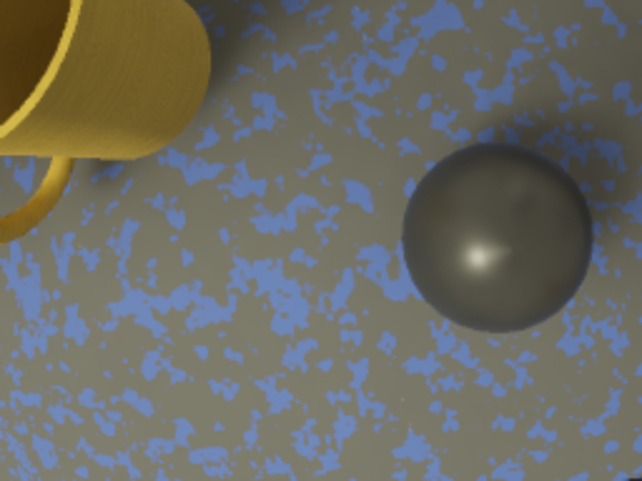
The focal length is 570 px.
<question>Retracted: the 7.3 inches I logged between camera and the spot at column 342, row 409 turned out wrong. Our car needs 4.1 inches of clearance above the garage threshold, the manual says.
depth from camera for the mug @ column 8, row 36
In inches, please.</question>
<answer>~7.6 inches</answer>
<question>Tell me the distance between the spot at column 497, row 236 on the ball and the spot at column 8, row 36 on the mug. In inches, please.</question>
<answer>~7.7 inches</answer>
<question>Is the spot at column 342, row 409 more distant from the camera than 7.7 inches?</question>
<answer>Yes</answer>
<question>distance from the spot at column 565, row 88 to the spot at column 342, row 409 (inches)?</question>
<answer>~6.5 inches</answer>
